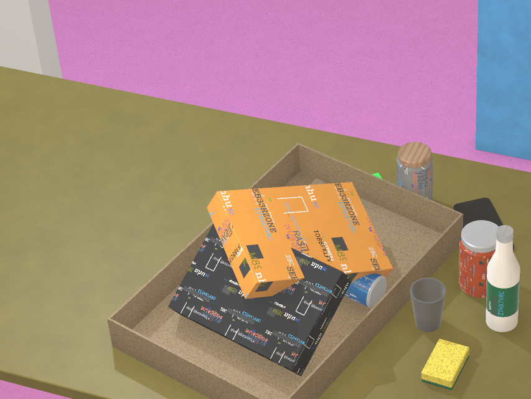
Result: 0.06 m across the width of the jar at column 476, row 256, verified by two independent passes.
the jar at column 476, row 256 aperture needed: 0.06 m
